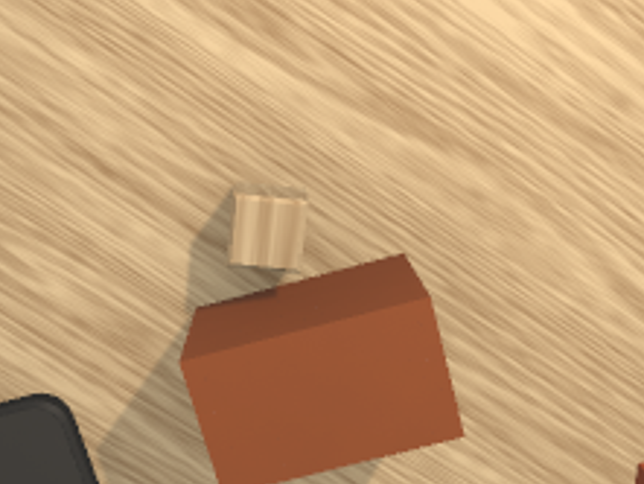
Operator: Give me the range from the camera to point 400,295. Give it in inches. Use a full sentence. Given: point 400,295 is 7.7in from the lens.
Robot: The z-distance from the camera to point 400,295 is 7.7in.
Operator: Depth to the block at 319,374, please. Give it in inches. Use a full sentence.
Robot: The range from the camera to the block at 319,374 is 7.6in.
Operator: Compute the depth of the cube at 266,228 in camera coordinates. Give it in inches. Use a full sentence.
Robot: The z-distance from the camera to the cube at 266,228 is 8in.
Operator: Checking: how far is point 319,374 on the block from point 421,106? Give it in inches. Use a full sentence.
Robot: The 3D distance between point 319,374 on the block and point 421,106 comes to 3.2in.
